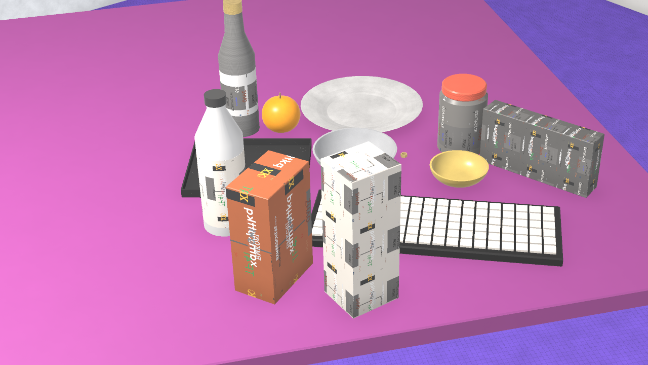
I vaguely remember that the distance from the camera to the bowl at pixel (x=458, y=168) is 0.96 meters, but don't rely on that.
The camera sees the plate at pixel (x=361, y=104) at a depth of 1.75 meters.
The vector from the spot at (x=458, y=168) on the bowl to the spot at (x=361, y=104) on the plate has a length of 0.26 meters.
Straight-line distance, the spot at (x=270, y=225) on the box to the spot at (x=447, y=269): 0.27 meters.
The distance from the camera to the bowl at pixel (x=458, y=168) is 1.57 meters.
